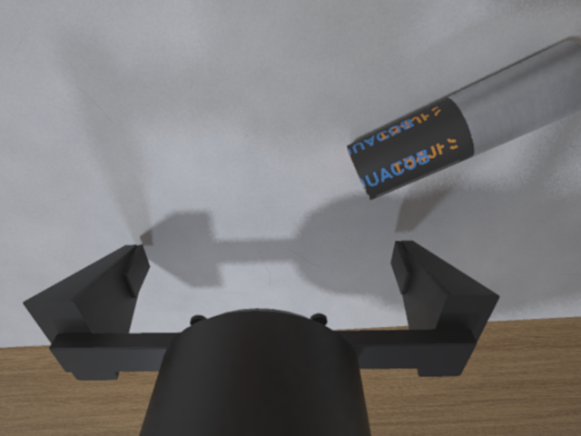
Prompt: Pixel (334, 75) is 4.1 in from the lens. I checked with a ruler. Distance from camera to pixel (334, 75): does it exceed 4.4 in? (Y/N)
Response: N

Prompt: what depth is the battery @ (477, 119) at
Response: 3.7 in

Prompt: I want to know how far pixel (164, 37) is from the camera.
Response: 3.8 in

